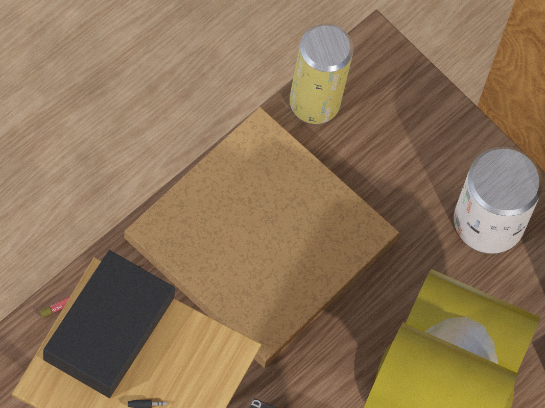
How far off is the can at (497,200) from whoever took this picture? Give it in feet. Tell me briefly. Roughly 8.6 feet from the viewpoint.
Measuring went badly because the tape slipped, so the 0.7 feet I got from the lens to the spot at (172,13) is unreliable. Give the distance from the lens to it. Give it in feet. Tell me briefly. That's 12 feet.
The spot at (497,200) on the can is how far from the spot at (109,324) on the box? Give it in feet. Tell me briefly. Just about 1.5 feet.
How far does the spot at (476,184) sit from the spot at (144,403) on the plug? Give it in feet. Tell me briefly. About 1.5 feet.
